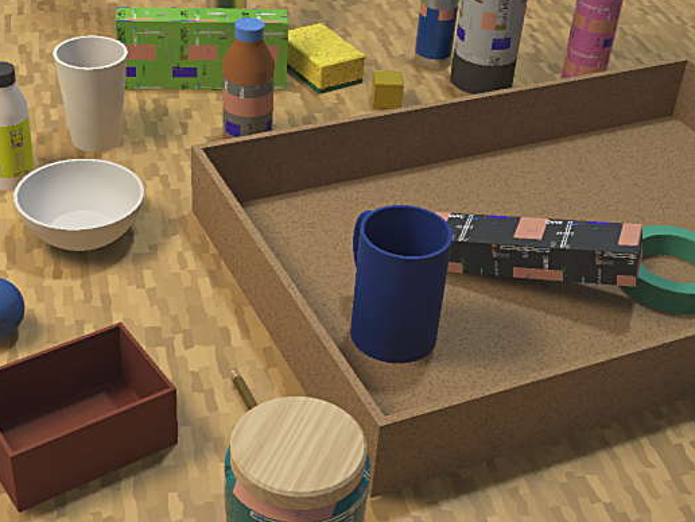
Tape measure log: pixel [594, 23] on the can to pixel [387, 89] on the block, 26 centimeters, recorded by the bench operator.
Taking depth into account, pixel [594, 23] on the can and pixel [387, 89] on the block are 26 centimeters apart.
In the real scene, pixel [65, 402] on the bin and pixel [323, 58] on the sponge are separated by 58.8 centimeters, point to point.
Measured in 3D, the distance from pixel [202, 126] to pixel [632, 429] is 59 centimeters.
